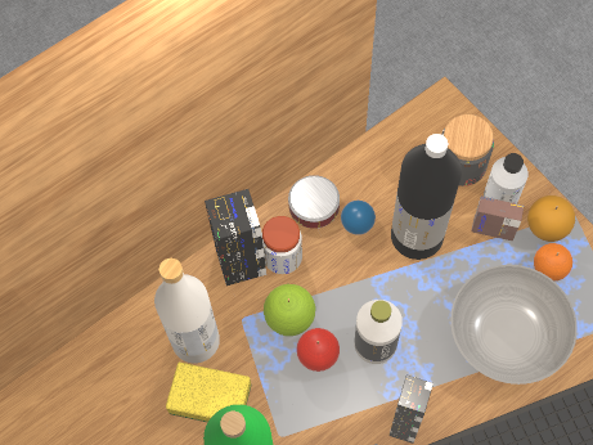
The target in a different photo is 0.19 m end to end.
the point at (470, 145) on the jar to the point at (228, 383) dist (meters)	0.54
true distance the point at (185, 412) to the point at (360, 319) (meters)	0.3
